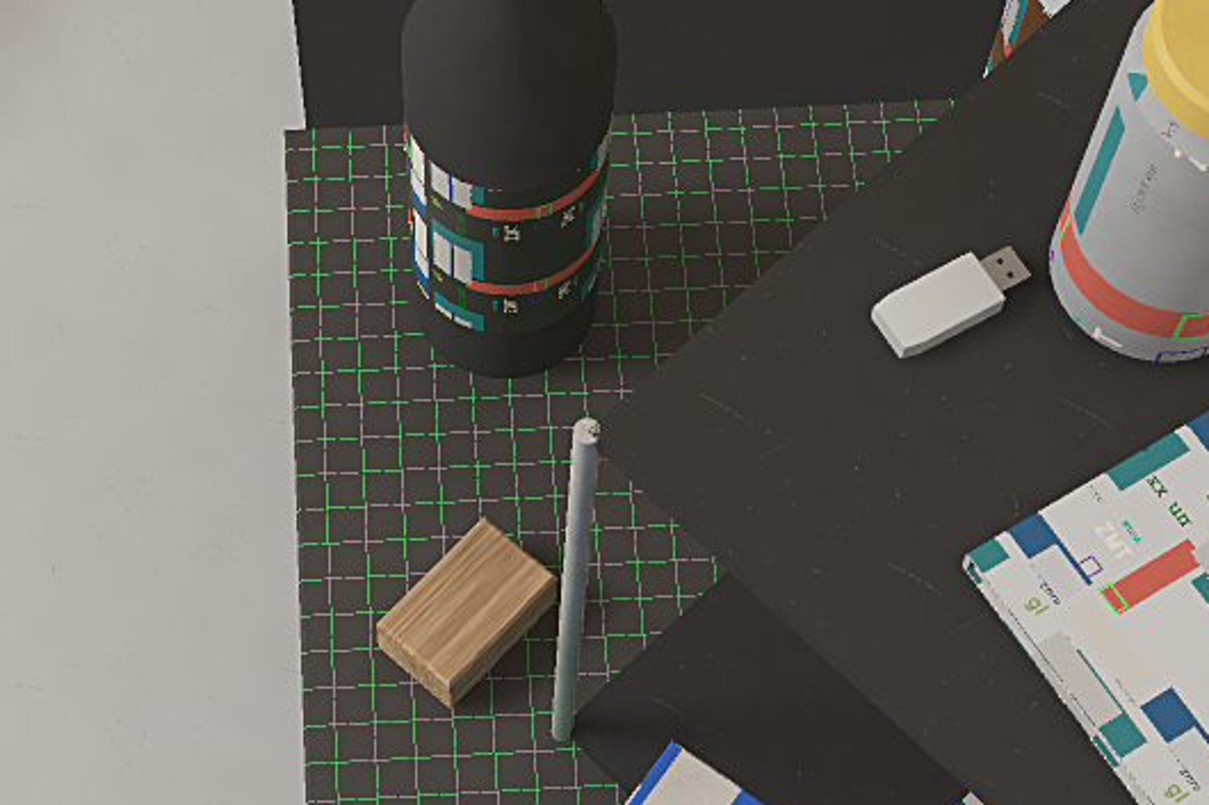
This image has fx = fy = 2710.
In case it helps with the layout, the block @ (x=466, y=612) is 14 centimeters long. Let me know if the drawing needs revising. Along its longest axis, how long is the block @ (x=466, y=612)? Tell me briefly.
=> No need to estimate: it's 14 centimeters.
